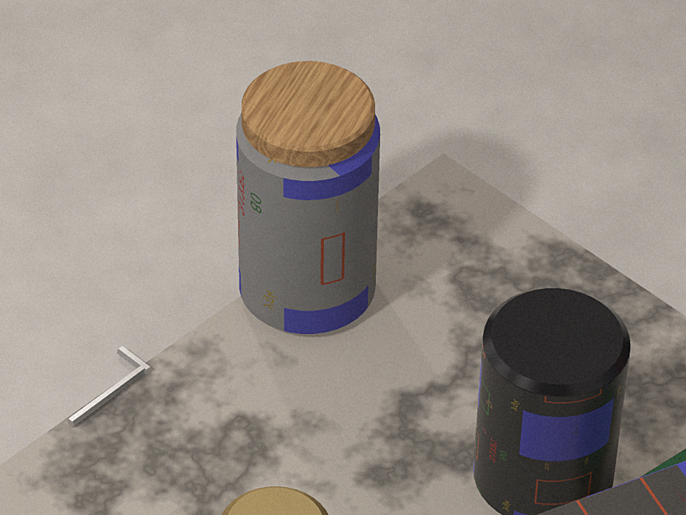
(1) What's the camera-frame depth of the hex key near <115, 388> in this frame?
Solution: 5 feet.
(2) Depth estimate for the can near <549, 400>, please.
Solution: 4 feet.
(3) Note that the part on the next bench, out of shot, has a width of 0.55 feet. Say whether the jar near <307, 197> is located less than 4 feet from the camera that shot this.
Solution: No.
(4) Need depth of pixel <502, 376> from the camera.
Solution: 4 feet.
